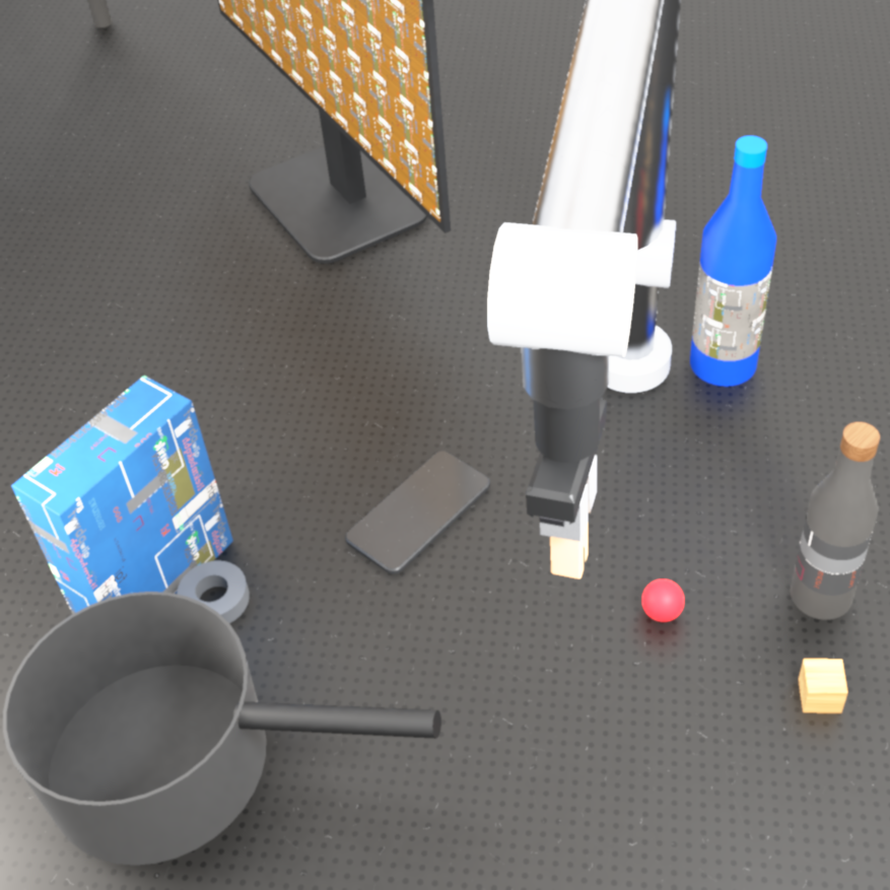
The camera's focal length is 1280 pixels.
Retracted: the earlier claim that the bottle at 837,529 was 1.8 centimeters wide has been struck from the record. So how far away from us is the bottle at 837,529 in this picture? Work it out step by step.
Physical span: about 5.8 cm
Edges: (806, 513), (873, 528)
Apparent span = sqrt((873 - 806)^2 + (528 - 513)^2) = 69 px
Depth = focal length * physical span / apparent span = 1280 * 5.8 / 69 = 107.6 cm
